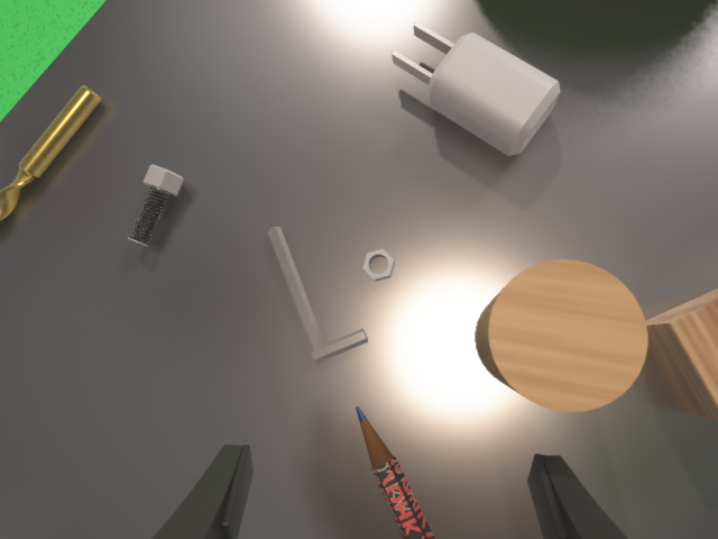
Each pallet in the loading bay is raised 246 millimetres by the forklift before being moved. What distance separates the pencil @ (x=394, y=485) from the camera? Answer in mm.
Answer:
The camera is 162 millimetres from the pencil @ (x=394, y=485).
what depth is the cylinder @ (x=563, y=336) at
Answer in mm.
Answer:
The cylinder @ (x=563, y=336) sits about 113 millimetres away.
